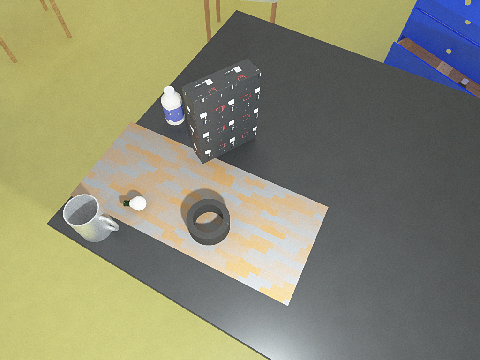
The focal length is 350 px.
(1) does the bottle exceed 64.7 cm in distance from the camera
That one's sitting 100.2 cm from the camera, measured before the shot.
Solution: yes
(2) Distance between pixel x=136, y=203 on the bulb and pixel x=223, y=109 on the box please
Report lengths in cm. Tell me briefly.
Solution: Straight line: 32.9 cm.
